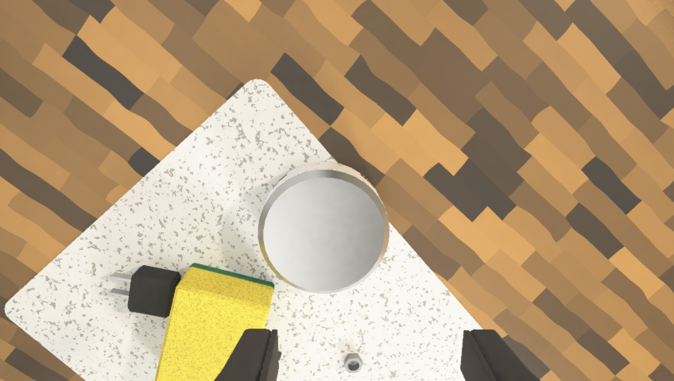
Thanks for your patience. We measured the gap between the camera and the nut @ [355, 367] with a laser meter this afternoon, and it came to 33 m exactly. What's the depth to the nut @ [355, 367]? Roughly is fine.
33 m can't be right. It looks like about 33 cm.

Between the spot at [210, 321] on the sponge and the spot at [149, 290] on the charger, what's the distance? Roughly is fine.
about 5 cm

